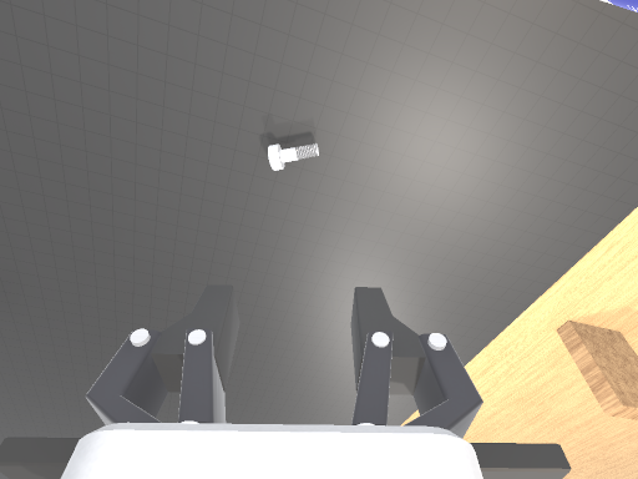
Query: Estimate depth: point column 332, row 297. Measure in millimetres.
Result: Around 328 mm.
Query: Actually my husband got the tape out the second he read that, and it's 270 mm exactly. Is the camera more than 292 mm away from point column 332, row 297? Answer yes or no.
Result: No.
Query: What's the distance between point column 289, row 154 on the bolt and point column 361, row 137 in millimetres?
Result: Around 37 mm.
